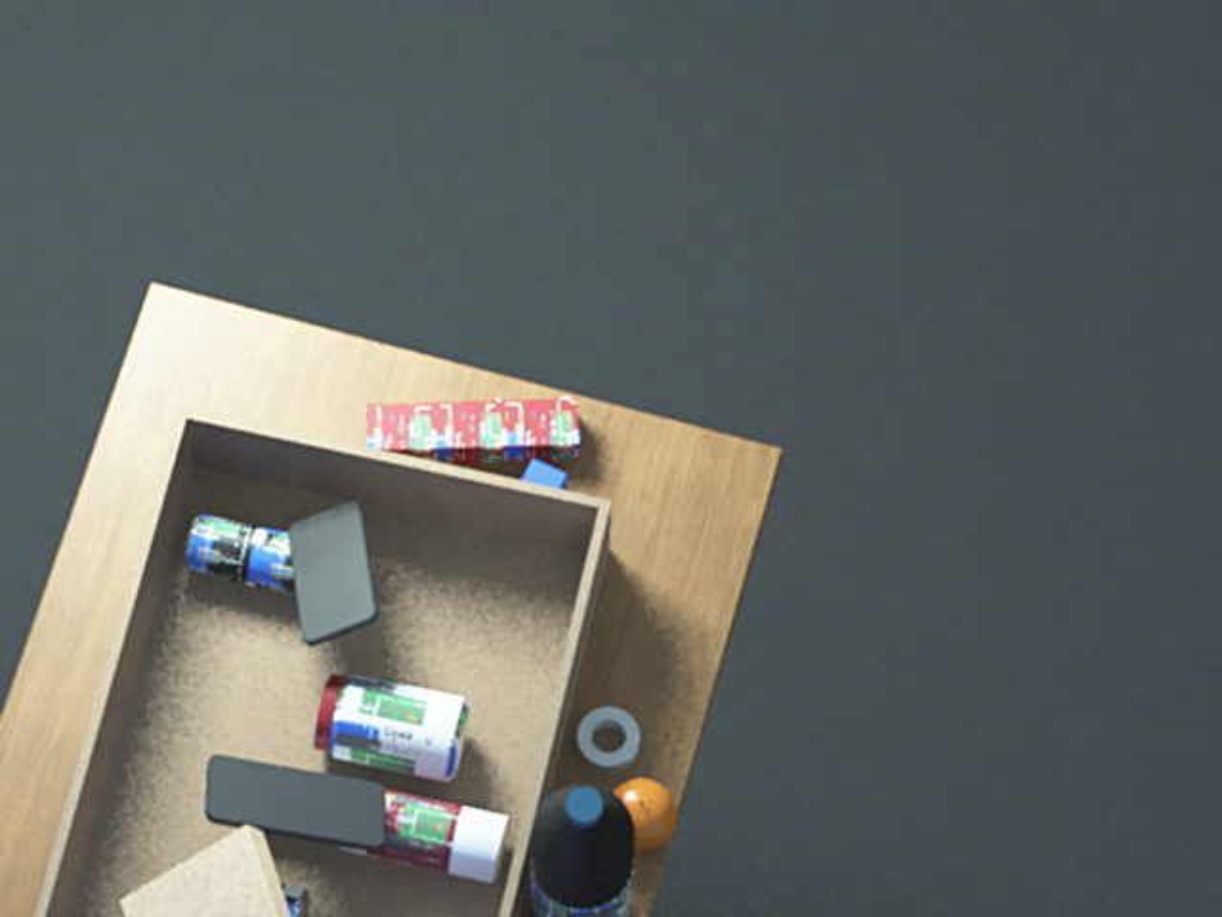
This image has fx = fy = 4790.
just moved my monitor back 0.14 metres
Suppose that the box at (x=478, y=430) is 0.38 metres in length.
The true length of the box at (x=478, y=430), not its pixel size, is 0.38 metres.
